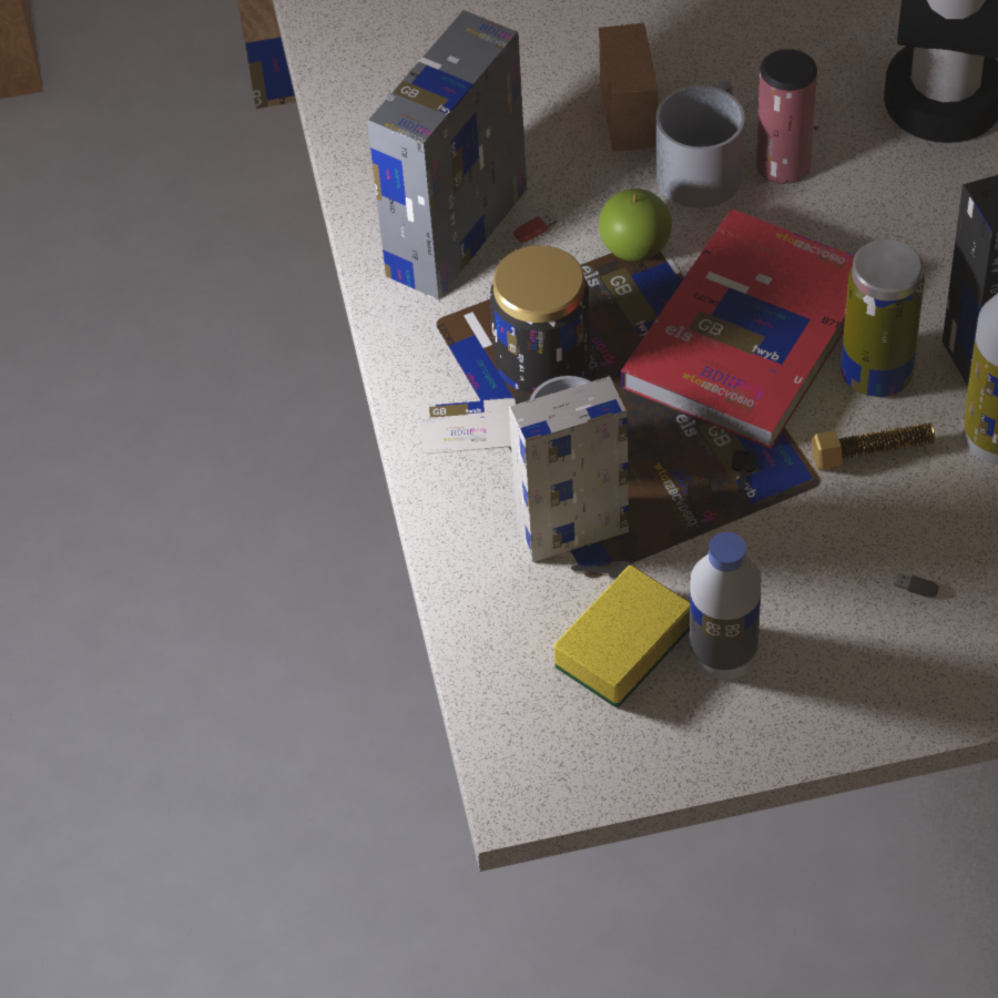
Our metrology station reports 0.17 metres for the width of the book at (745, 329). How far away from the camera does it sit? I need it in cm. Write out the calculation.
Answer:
True span ≈ 17.0 cm (your figure)
Opposite edges: (678, 284), (818, 372)
Apparent span = √((818 - 678)² + (372 - 284)²) = 165 px
Focal length ≈ 2760 px
Depth = focal length · true span / apparent span = 2760 · 17.0 / 165 = 284.4 cm
